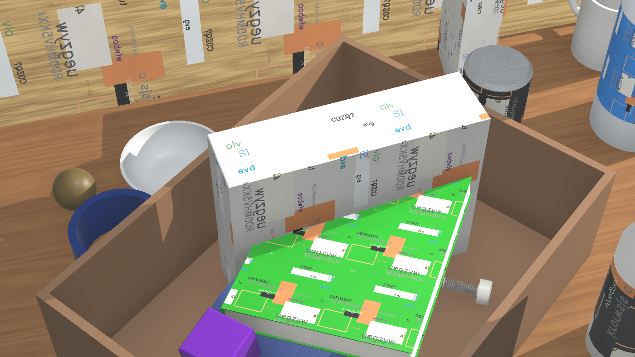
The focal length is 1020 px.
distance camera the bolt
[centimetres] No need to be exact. approximately 93 centimetres
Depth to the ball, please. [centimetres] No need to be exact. approximately 99 centimetres
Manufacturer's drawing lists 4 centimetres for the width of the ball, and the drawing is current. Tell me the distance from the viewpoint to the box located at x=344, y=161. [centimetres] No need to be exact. approximately 80 centimetres
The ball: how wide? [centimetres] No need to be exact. 4 centimetres
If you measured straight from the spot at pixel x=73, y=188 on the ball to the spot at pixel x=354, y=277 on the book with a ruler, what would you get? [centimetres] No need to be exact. approximately 31 centimetres
